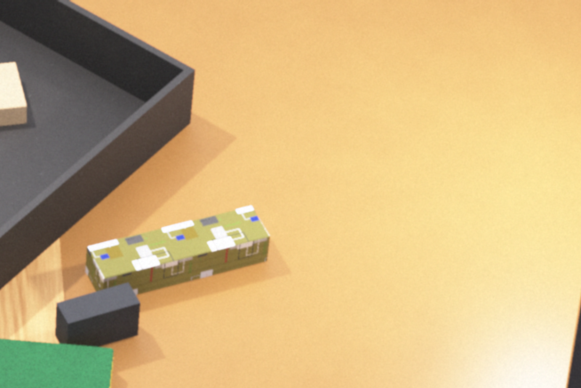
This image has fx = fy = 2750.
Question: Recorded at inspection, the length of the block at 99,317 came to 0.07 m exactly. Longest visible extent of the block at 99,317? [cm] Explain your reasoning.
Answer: True size = 7.0 cm, as given
So the length is 7.0 cm.
